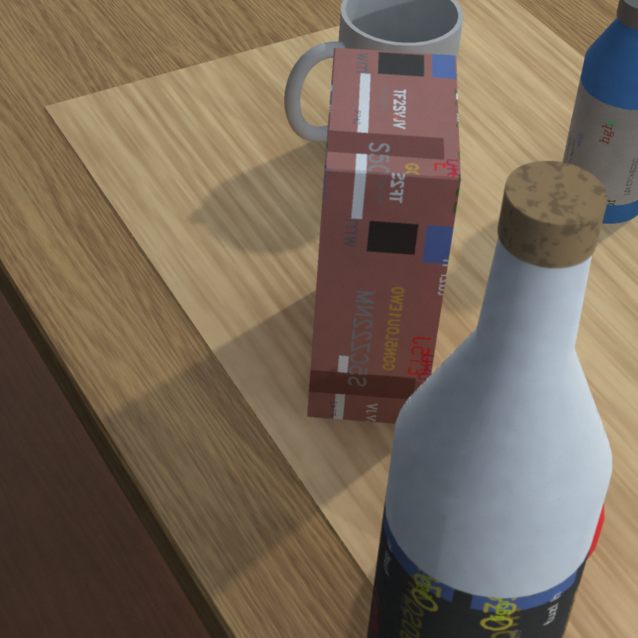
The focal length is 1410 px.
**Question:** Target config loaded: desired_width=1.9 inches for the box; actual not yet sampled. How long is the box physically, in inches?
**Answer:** 7.6

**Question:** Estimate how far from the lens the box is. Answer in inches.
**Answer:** 25.9

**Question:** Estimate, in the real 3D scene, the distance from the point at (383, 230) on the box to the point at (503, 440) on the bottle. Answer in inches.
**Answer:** 8.5

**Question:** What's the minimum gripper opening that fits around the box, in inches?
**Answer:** 2.4

